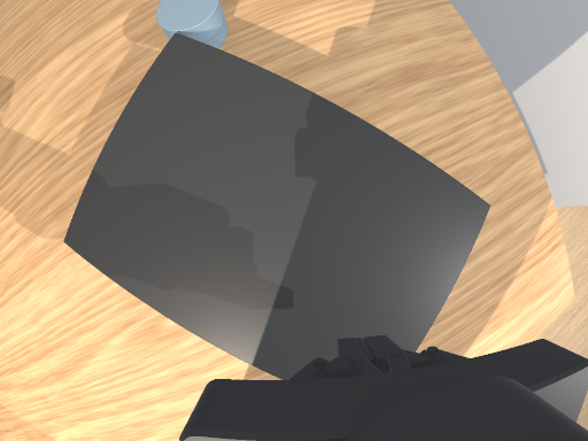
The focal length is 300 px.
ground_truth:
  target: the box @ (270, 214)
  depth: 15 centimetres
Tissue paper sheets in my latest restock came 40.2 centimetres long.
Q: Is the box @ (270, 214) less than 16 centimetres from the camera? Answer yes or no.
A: Yes.
